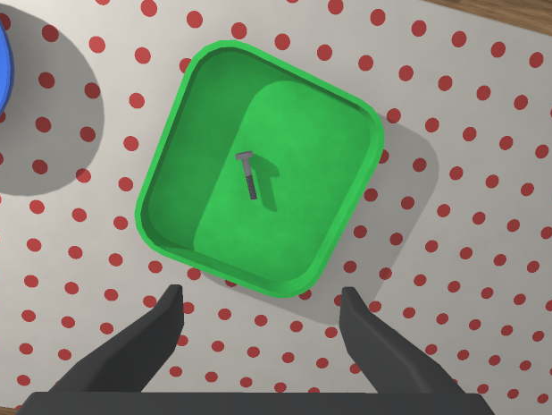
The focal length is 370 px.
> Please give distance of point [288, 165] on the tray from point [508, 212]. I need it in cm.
That's roughly 27.4 cm.
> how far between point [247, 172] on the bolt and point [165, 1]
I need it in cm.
It comes to 18.9 cm.
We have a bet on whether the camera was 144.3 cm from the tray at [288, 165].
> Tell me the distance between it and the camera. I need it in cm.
41.9 cm from the camera.
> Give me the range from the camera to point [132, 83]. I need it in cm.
That's 39.2 cm.
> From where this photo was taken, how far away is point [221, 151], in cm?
That's 41.2 cm.
